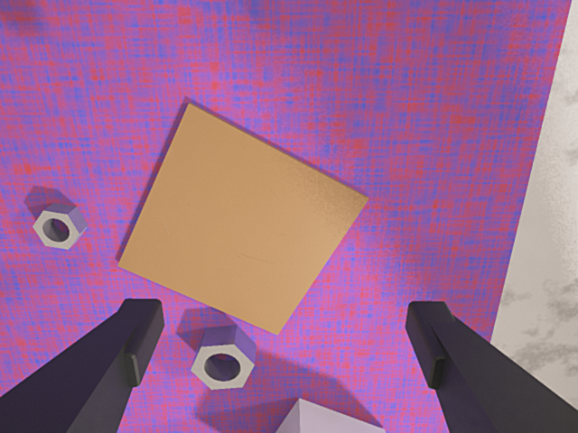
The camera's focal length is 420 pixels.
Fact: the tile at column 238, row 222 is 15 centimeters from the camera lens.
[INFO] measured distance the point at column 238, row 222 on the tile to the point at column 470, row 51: 9 centimeters.
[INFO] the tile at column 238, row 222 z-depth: 15 centimeters.
